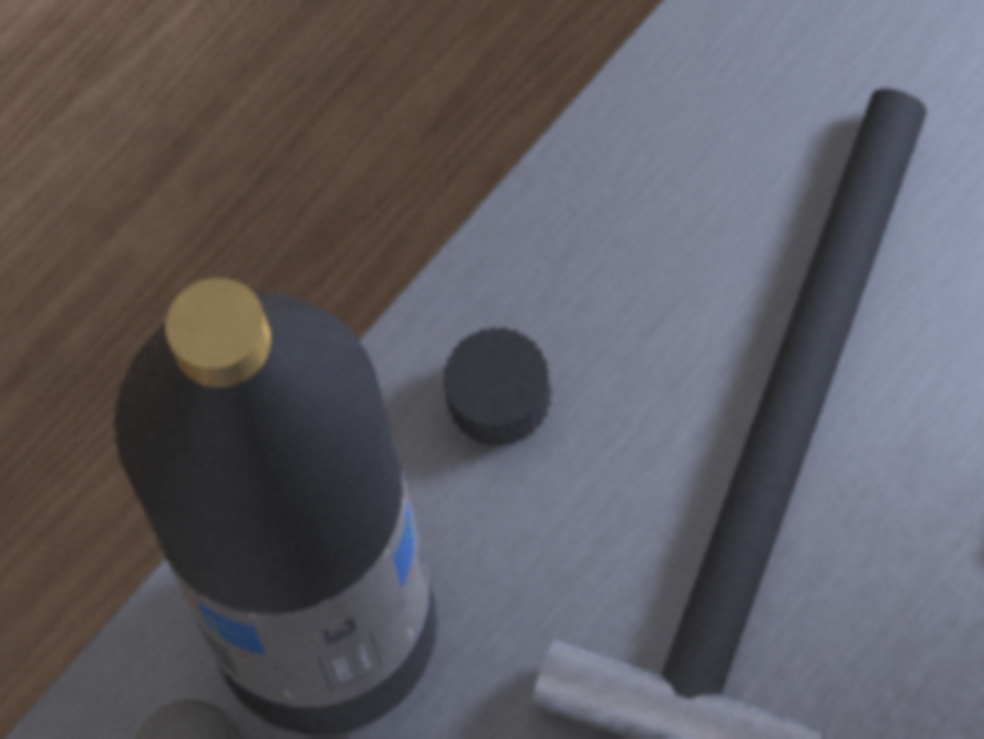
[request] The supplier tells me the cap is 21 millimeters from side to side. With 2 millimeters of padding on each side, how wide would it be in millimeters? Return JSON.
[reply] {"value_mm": 25}
